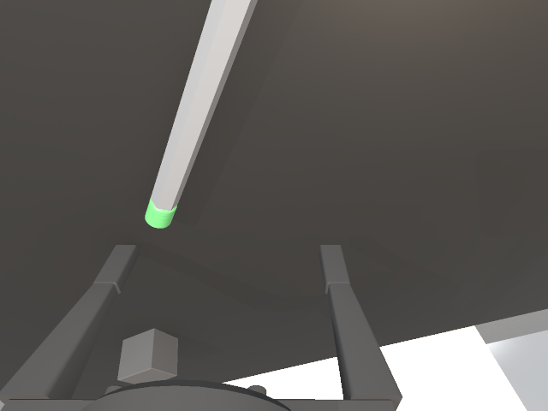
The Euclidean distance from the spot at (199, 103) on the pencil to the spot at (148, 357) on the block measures 0.181 m.
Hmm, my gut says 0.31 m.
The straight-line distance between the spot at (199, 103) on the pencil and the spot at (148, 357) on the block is 0.181 m.
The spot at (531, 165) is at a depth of 0.161 m.
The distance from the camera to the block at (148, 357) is 0.205 m.
